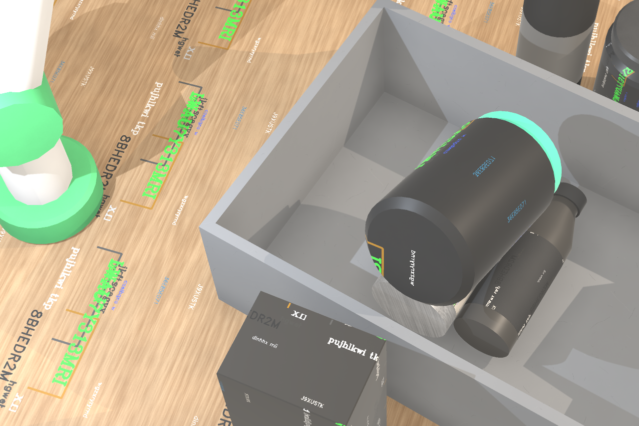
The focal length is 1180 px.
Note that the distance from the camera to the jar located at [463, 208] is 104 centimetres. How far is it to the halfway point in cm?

52

